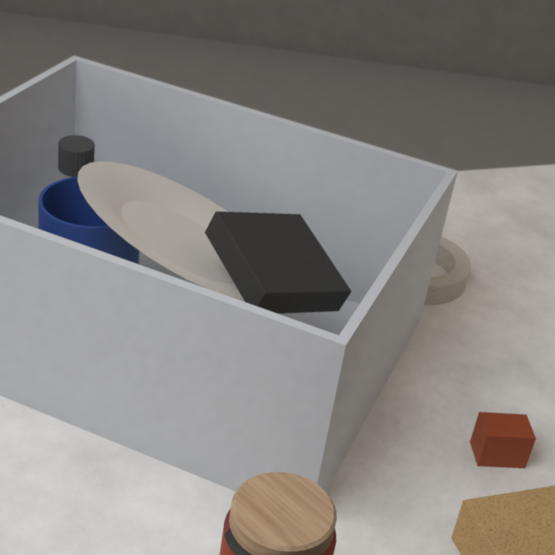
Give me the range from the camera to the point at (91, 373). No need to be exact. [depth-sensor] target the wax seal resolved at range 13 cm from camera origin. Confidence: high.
81 cm from the camera.
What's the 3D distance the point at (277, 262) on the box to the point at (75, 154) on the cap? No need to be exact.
Roughly 23 cm.
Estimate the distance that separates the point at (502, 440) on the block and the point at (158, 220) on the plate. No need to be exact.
About 34 cm, straight-line.
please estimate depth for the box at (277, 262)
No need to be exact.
Somewhere near 83 cm.
